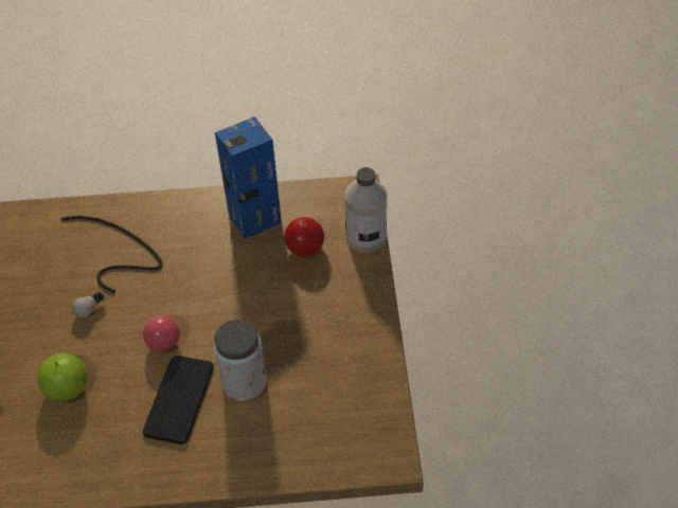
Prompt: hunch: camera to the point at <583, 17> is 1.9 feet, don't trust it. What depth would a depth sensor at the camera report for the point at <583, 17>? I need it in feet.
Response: Approx. 10.1 feet

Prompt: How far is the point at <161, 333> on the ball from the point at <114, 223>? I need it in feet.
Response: Approx. 1 foot

